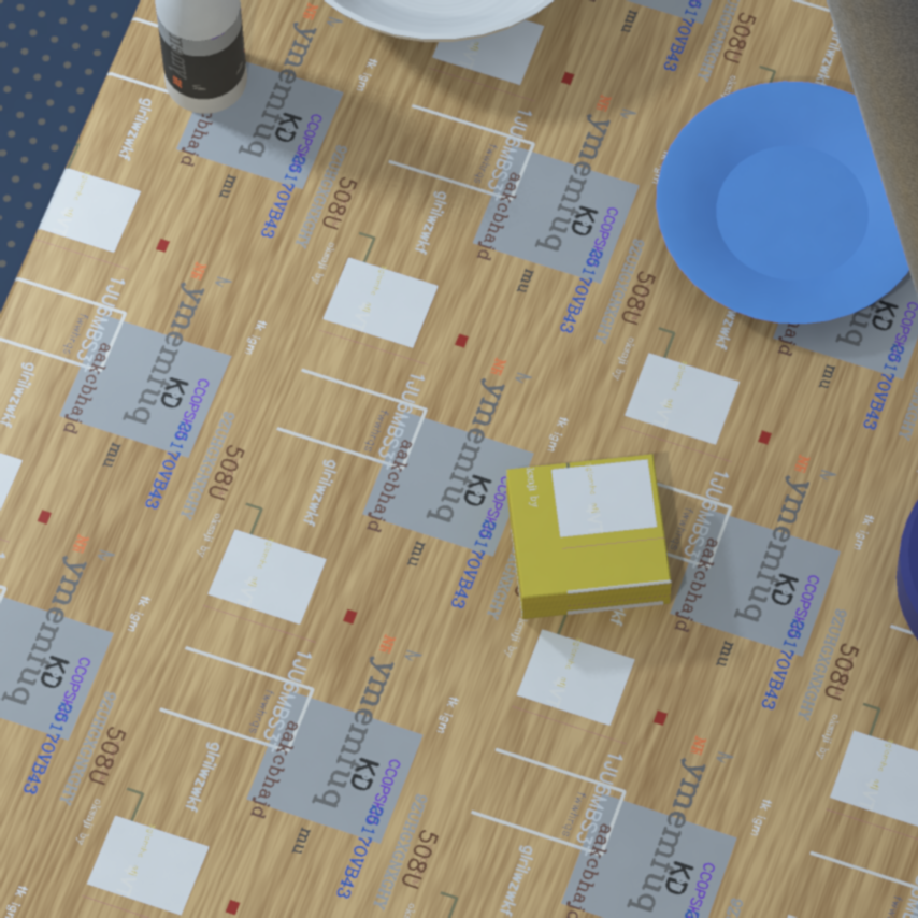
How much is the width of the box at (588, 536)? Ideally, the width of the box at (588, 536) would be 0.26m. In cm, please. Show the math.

Depth: about 262.5 cm
Edges: (513, 544), (662, 528)
Apparent span = sqrt((662 - 513)^2 + (544 - 528)^2) = 150 px
Focal length: about 5280 px
Actual span = depth * apparent span / focal length = 262.5 * 150 / 5280 = 7.5 cm
